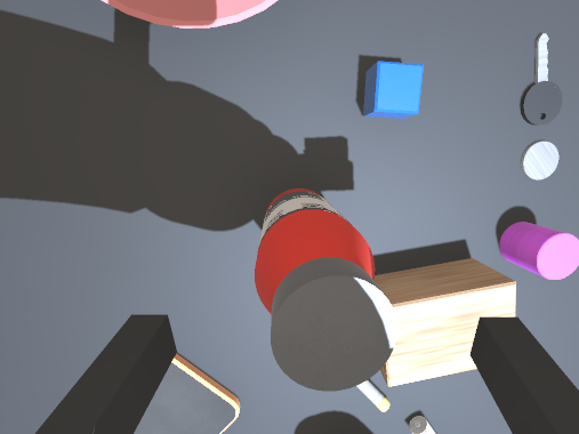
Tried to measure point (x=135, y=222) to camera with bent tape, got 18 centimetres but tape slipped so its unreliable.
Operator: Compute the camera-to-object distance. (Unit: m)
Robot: 0.195 m from the camera.
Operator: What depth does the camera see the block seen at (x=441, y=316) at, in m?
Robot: The depth is 0.166 m.
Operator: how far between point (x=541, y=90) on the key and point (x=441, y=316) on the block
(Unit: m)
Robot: ~0.149 m
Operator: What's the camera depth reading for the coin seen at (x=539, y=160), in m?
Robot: Looks like 0.193 m.
